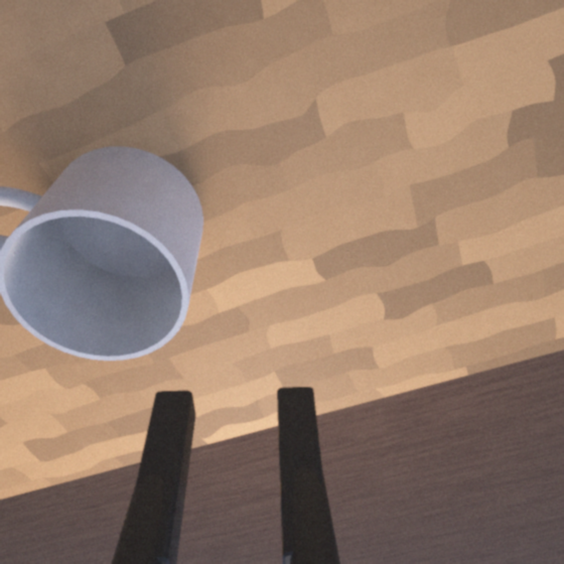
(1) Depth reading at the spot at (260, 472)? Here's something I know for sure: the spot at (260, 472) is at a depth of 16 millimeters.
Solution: It looks closer to 1798 millimeters, so I'd double-check that 16 millimeters.
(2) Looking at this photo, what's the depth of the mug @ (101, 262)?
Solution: 305 millimeters.
